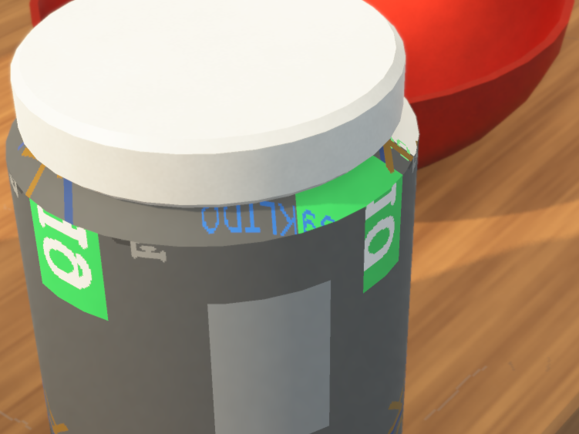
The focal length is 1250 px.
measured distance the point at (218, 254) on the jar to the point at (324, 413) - 2 inches
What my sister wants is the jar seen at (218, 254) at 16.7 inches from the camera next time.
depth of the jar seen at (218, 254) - 9.2 inches
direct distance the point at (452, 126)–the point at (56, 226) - 6.8 inches
